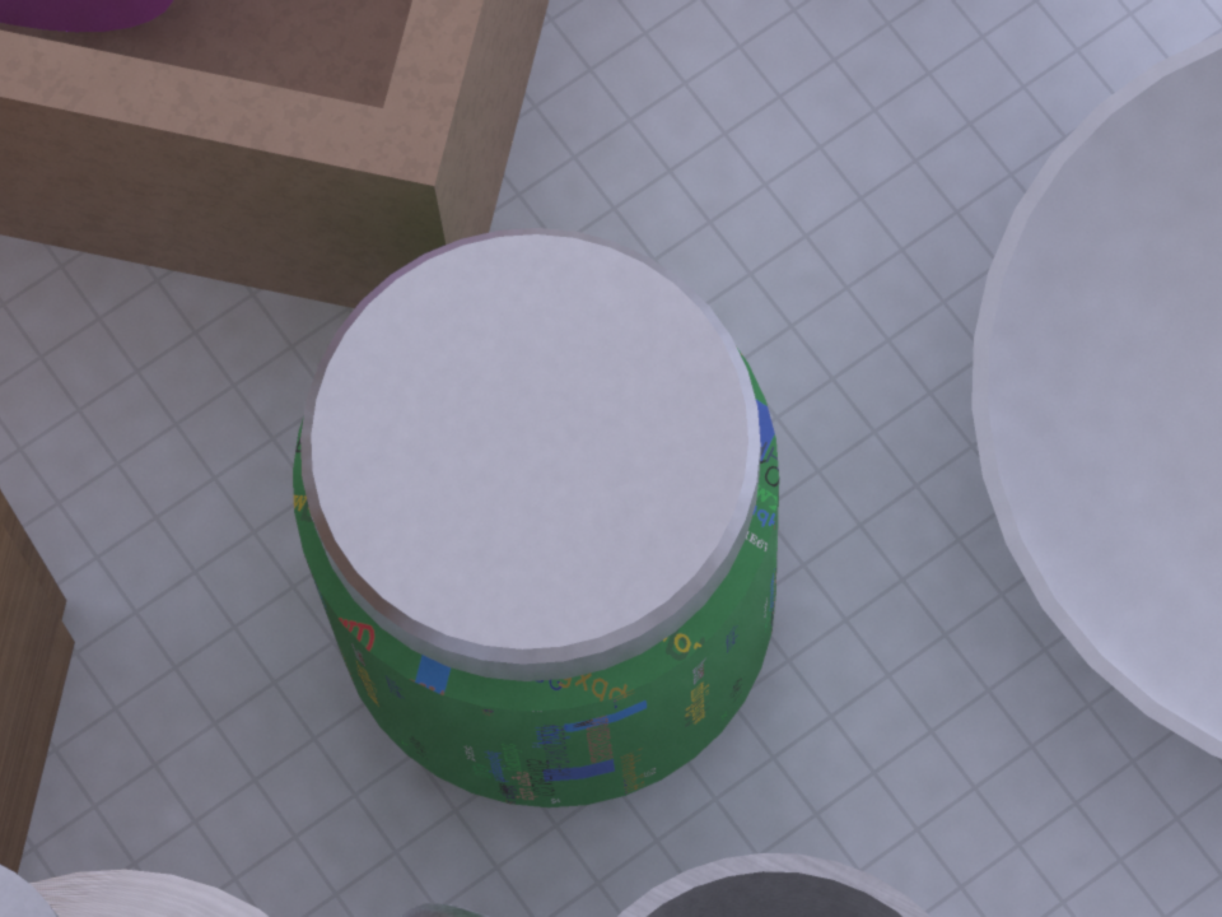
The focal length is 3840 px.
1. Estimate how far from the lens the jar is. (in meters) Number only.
0.642
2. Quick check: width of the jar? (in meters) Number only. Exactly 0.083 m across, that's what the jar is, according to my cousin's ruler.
0.083
